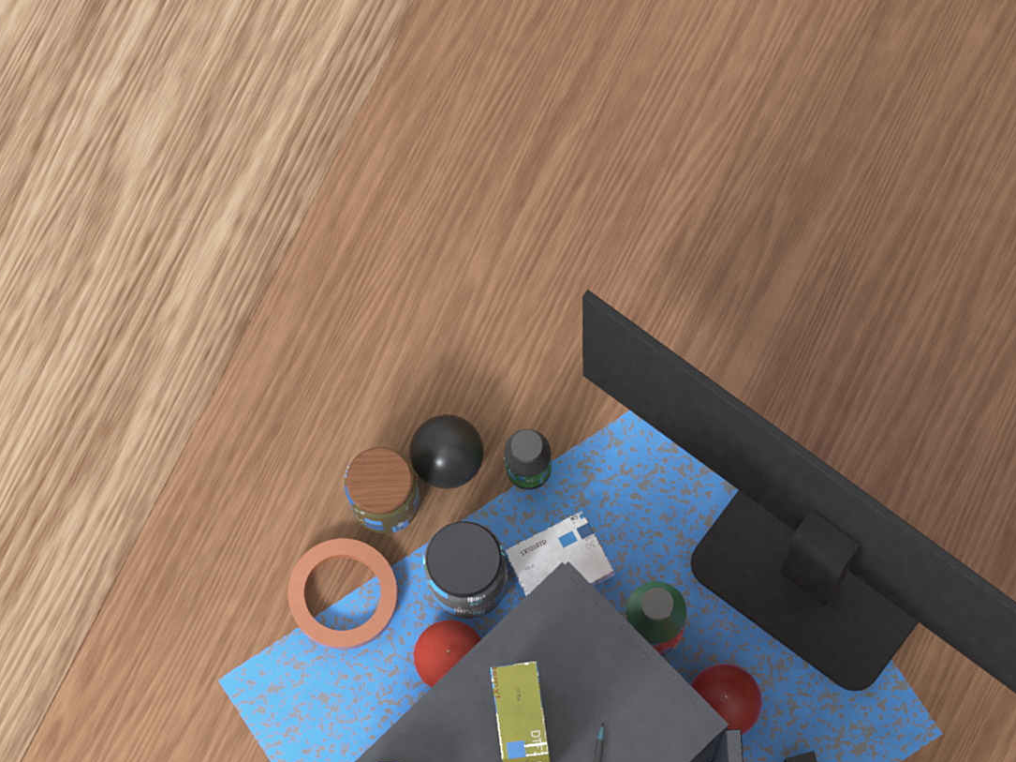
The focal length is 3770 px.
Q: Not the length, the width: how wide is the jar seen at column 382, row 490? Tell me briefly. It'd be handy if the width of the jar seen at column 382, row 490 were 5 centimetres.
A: Close to 7 centimetres.
